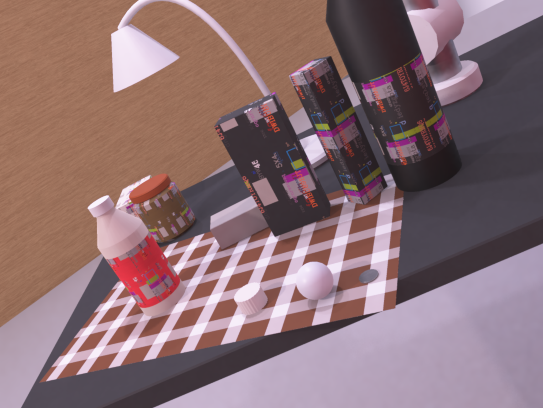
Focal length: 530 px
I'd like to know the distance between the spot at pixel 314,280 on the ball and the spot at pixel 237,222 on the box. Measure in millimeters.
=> Approximately 260 millimetres.
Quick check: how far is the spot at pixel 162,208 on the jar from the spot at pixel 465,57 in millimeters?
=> About 654 millimetres apart.
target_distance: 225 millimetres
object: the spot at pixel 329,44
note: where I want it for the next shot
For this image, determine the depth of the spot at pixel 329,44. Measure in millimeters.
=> It's roughly 5074 millimetres from the lens.
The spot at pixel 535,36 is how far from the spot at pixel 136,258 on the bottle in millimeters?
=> ~802 millimetres
